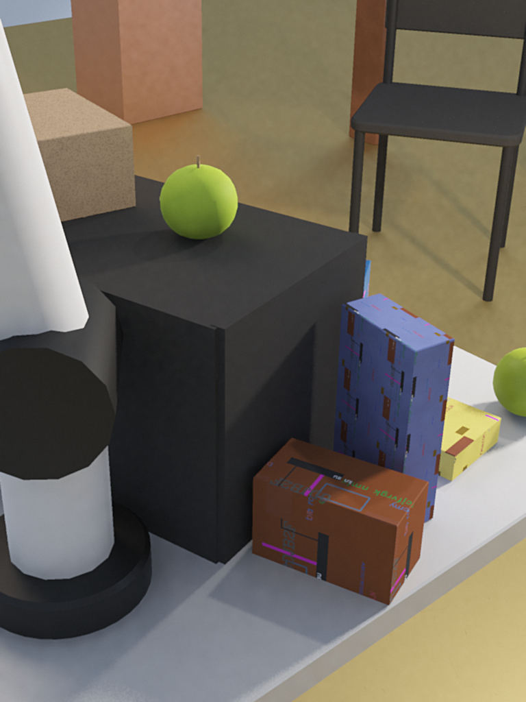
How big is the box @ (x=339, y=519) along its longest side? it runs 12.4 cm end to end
12.4 cm.
